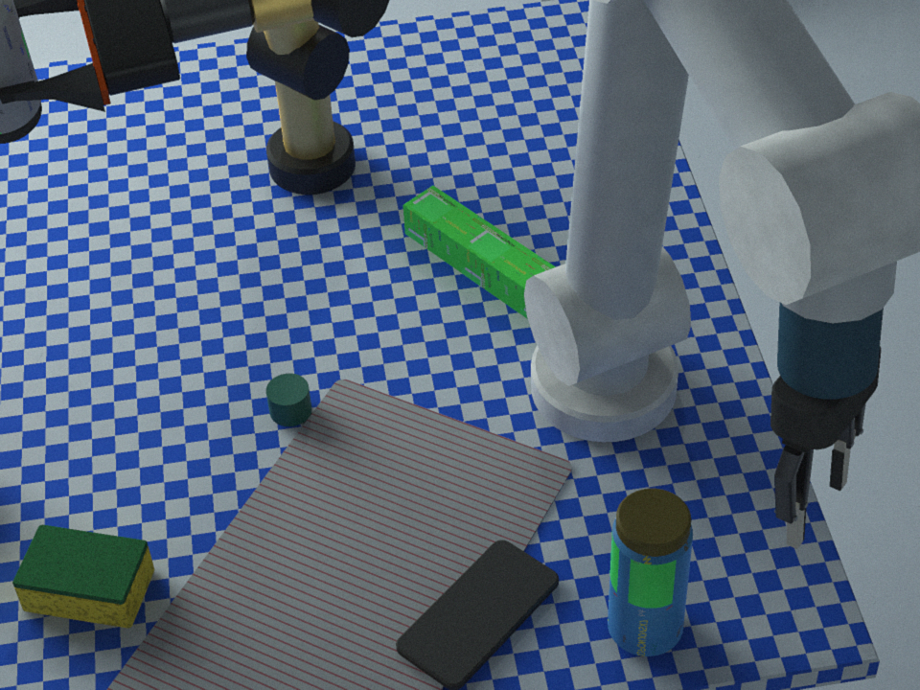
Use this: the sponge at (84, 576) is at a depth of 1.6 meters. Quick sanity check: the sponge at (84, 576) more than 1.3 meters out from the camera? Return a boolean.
True
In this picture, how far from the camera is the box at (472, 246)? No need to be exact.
~1.9 meters
